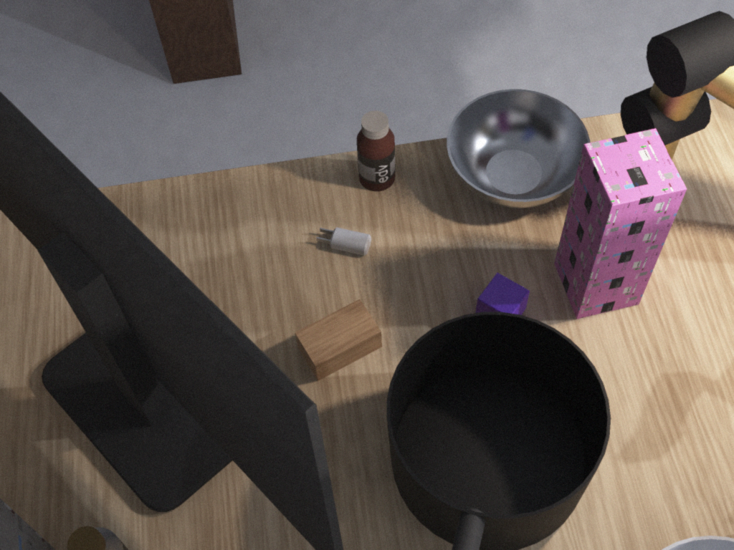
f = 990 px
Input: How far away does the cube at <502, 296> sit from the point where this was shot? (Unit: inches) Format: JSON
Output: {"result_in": 40.7}
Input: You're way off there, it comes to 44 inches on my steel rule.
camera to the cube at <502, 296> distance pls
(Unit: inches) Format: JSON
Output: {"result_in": 44}
